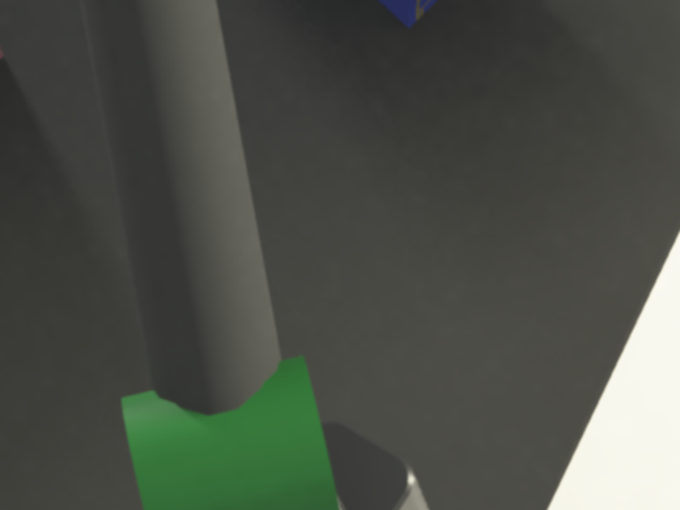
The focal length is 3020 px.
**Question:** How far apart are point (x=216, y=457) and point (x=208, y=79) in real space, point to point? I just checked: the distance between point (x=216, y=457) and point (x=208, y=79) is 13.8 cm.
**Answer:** 13.8 cm

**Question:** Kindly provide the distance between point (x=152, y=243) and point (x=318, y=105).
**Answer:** 52.3 cm

